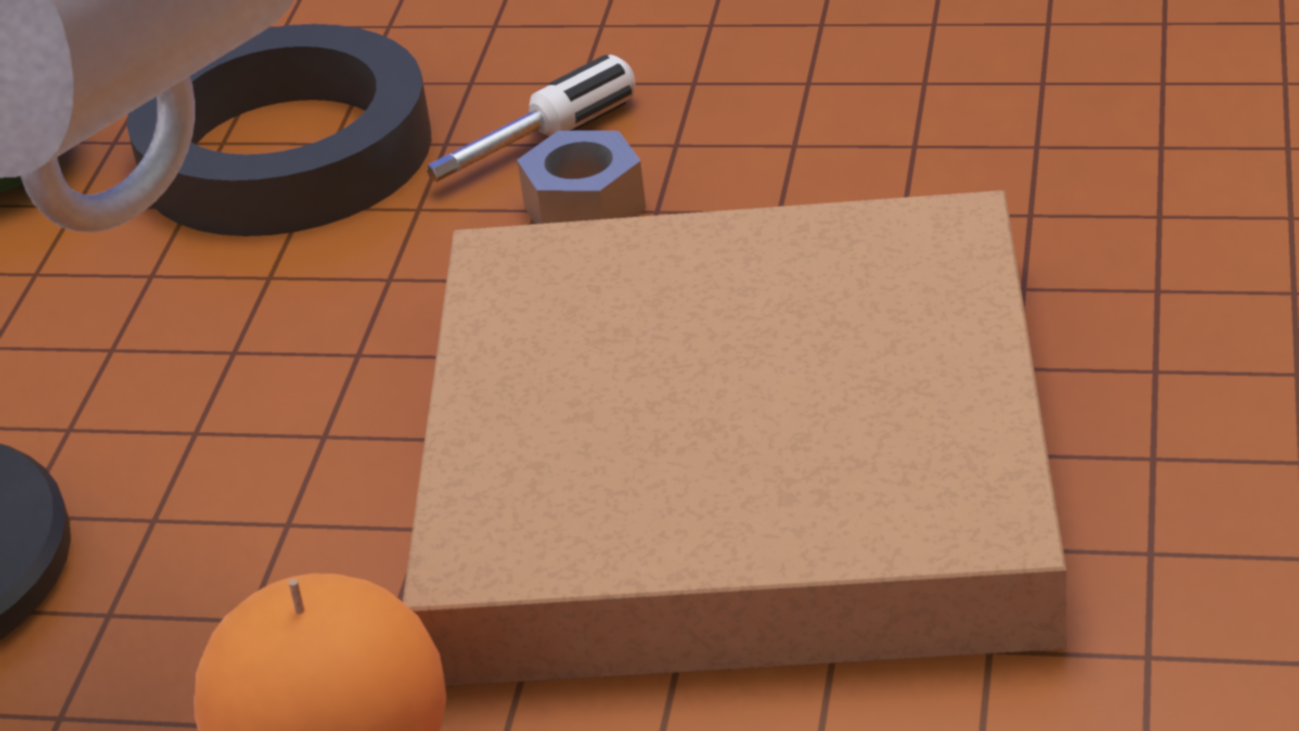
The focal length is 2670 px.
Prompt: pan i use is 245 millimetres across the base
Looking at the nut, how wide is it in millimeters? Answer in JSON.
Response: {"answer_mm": 43}

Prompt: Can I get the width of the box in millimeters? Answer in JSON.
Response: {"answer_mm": 183}

